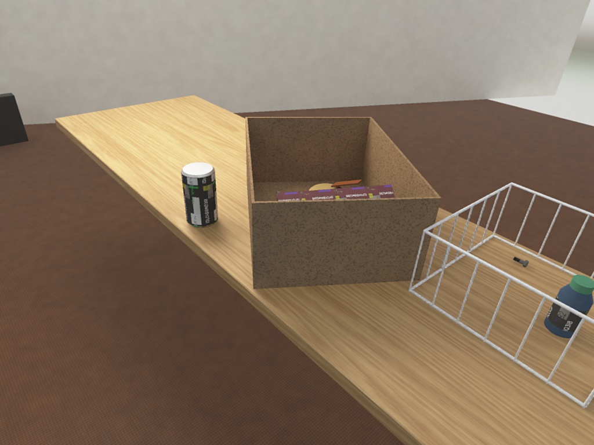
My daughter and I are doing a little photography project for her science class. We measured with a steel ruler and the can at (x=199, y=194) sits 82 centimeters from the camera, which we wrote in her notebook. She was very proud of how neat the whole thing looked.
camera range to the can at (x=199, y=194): 82 centimeters.
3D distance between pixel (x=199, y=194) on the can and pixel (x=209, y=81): 333.4 centimeters.
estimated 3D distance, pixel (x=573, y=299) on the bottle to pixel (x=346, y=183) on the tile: 48.6 centimeters.
